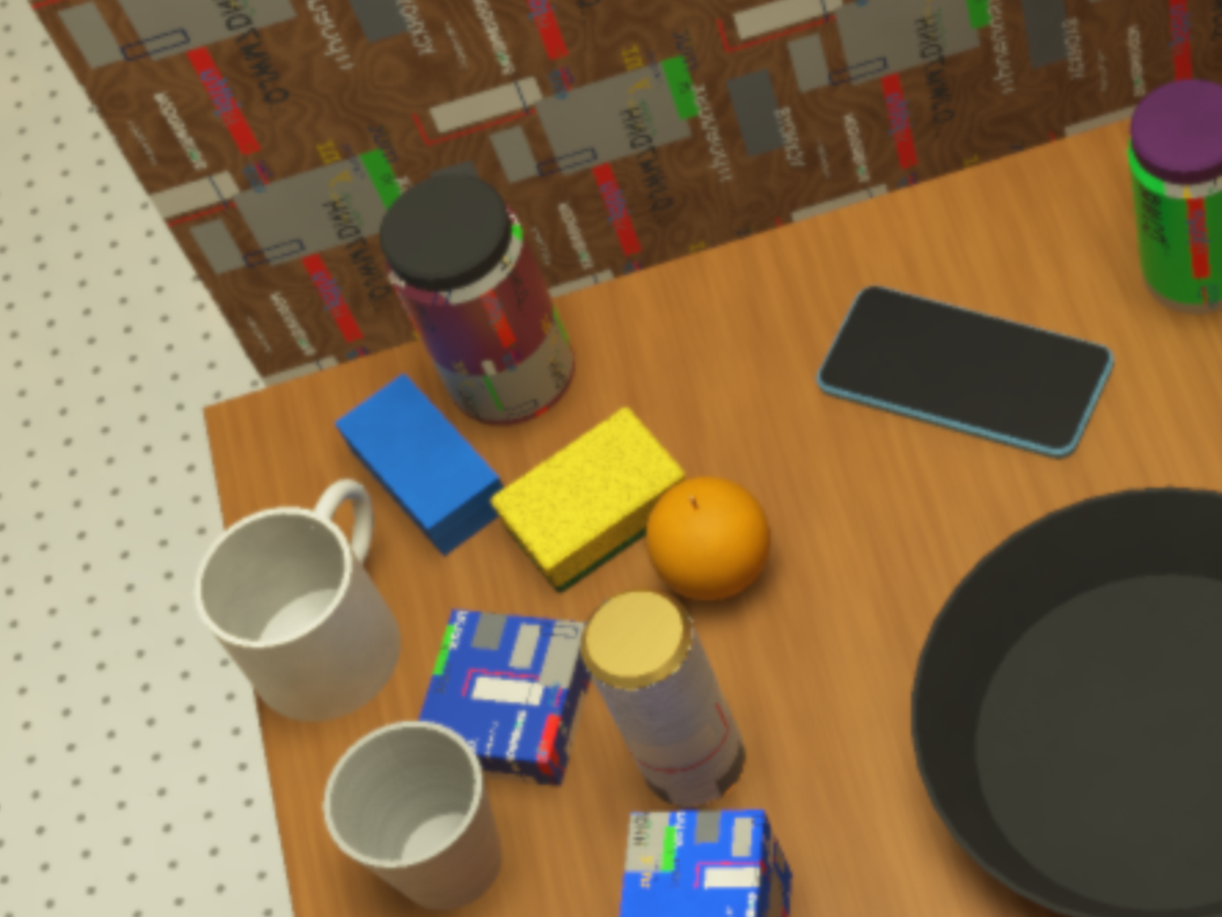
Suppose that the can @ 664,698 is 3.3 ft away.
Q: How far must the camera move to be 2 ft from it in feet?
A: Going by the figure you gave, it's 1.3 ft.
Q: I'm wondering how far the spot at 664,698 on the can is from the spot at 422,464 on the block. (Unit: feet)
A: 0.7 ft
